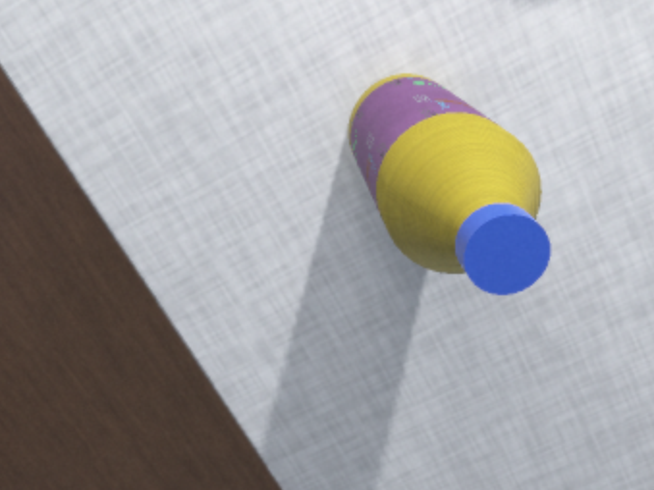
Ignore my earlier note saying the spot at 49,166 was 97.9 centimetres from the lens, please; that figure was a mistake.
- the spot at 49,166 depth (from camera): 130.8 centimetres
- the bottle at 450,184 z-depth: 28.8 centimetres
